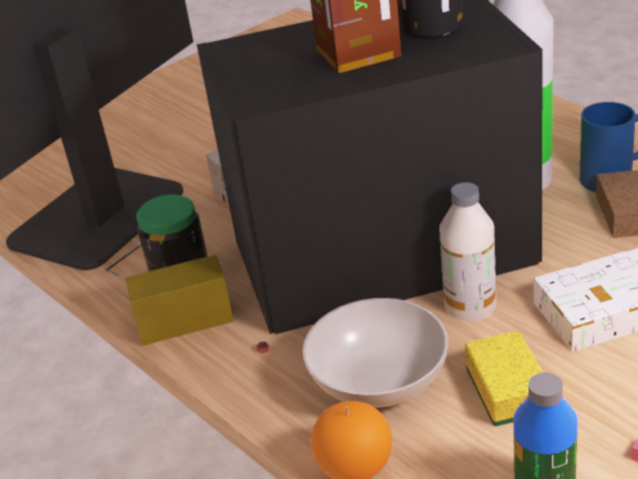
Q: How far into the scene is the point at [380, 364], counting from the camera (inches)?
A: Looks like 45.8 inches.
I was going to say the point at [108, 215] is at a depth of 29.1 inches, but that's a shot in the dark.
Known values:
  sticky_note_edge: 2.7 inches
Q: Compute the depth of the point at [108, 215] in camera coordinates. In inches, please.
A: Somewhere near 57.7 inches.
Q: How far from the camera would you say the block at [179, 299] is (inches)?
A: Around 48.3 inches.
